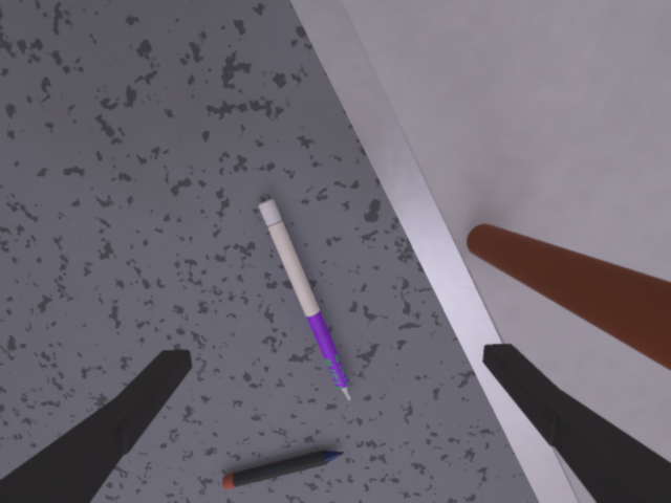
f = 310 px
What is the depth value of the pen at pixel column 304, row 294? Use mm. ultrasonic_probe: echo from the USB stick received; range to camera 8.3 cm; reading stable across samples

193 mm

